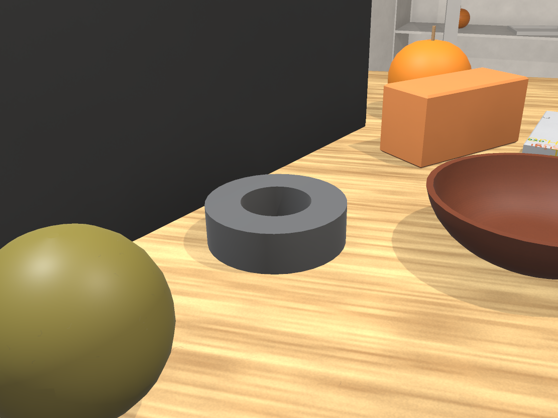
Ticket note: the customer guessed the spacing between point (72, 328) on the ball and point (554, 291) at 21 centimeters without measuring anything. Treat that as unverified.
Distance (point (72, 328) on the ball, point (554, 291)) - 17.8 centimeters
